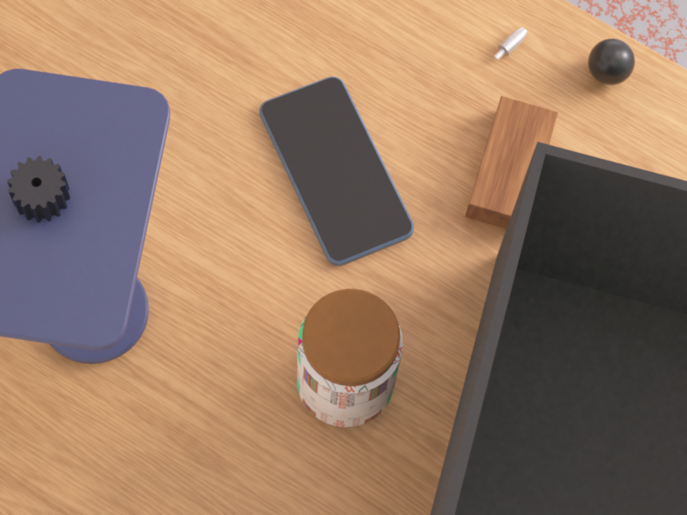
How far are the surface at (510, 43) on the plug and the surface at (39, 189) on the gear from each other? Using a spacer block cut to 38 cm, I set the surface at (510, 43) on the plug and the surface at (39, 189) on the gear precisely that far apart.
38 cm
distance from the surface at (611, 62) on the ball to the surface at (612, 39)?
2 cm
